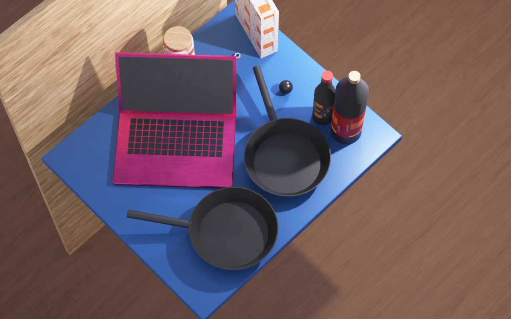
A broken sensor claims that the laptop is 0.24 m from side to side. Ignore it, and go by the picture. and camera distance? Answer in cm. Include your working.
Physical size: about 33.1 cm
Edges: (119, 118), (235, 122)
Size in pixels = sqrt((235 - 119)^2 + (122 - 118)^2) = 116 px
Focal length: about 1130 px
Distance = focal length * physical size / size in pixels = 1130 * 33.1 / 116 = 322.4 cm
